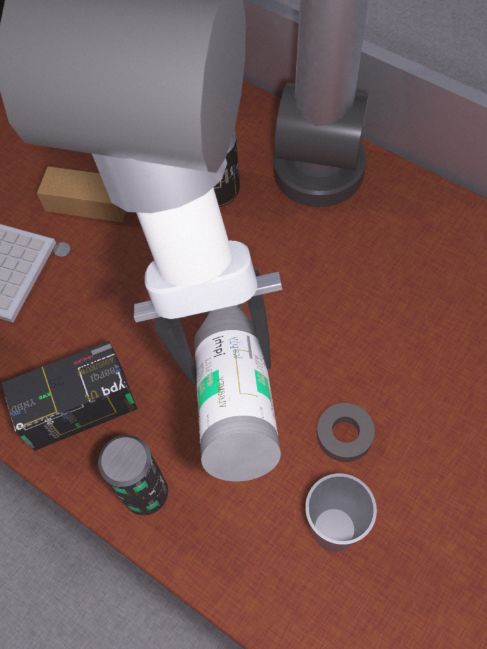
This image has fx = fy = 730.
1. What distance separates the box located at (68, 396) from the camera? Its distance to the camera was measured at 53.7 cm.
It's 53.7 cm, as stated.
